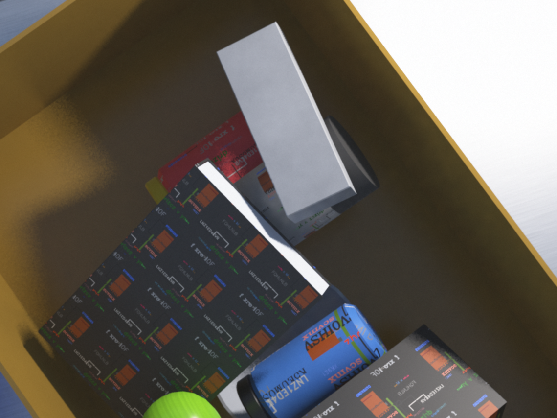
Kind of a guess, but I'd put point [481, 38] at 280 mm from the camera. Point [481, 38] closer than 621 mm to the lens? No
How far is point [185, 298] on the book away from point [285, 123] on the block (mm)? 168 mm
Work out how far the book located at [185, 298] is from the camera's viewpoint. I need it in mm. 900 mm
